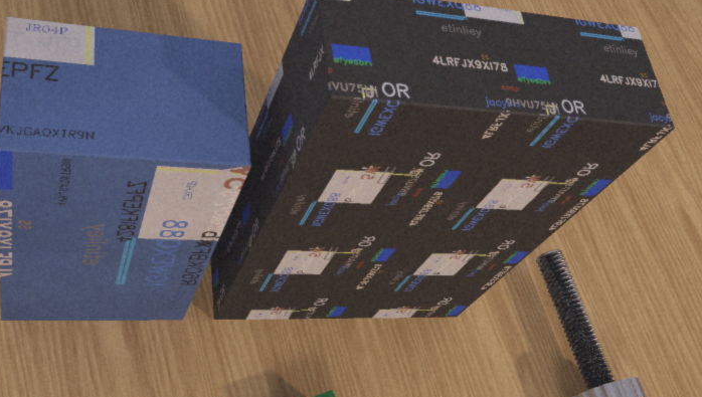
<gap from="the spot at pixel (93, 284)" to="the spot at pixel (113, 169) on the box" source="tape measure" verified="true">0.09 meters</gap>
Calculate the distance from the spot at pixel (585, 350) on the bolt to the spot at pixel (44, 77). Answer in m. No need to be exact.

I get 0.28 meters.

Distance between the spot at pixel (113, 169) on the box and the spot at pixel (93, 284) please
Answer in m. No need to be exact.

From what you told me, 0.09 meters.

